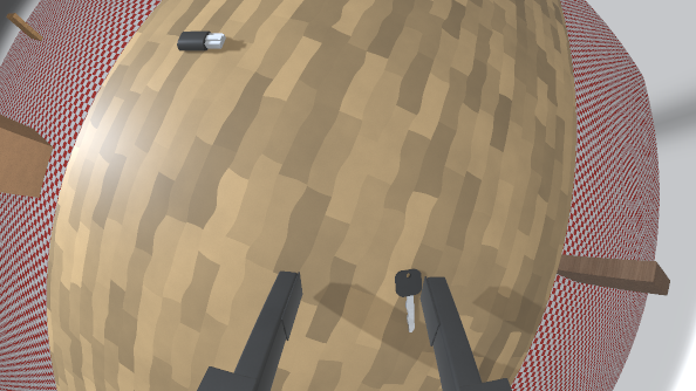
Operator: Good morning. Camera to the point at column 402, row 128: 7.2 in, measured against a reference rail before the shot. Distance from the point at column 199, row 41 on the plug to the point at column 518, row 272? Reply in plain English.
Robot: Straight-line distance, the point at column 199, row 41 on the plug to the point at column 518, row 272: 12.9 in.
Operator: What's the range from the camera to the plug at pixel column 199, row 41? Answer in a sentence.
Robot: The plug at pixel column 199, row 41 is at a depth of 6 in.
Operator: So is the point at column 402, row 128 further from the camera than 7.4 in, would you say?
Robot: No
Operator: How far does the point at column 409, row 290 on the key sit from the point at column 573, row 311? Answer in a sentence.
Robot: In the real scene, the point at column 409, row 290 on the key and the point at column 573, row 311 are separated by 80.3 in, point to point.
